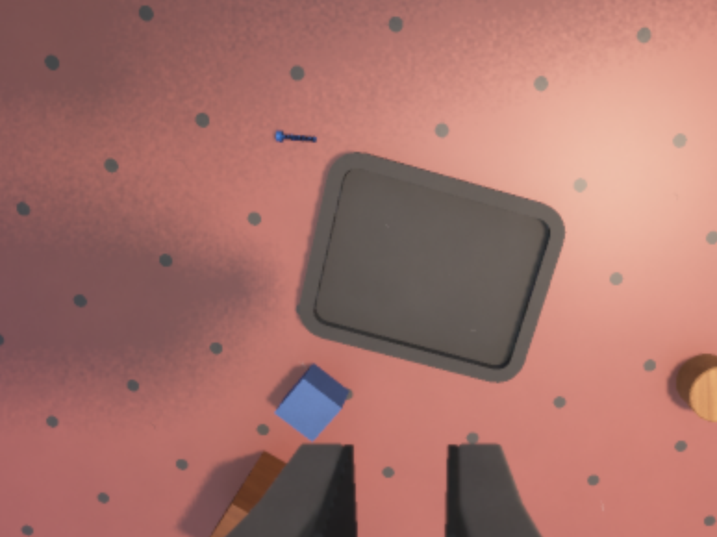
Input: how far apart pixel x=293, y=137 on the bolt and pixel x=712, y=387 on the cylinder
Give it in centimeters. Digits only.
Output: 25.1
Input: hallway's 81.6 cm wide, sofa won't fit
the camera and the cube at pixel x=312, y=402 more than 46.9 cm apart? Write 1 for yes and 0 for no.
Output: 0
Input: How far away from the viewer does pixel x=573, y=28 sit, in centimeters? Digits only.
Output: 31.4
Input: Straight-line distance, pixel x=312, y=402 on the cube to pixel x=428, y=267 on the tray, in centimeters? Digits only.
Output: 9.4
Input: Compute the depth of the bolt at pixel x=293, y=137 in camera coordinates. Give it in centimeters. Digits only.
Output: 33.9
